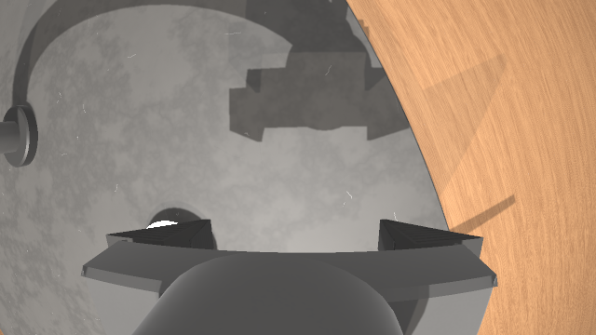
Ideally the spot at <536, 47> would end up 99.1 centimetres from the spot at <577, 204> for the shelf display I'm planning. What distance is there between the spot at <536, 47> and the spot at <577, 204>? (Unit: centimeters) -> 80.2
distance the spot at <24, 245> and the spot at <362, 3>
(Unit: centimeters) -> 114.5
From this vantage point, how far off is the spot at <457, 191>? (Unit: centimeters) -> 97.2
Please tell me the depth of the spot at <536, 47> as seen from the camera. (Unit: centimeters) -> 87.1
